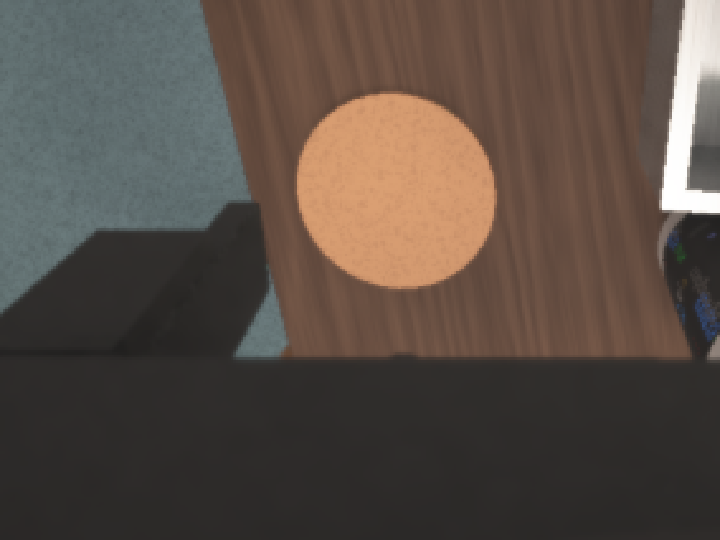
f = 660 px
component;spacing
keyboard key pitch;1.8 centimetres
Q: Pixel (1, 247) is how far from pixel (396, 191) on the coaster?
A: 154.3 centimetres
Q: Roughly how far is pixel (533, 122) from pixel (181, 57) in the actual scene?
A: 117.8 centimetres
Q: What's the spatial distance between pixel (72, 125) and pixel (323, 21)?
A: 130.9 centimetres
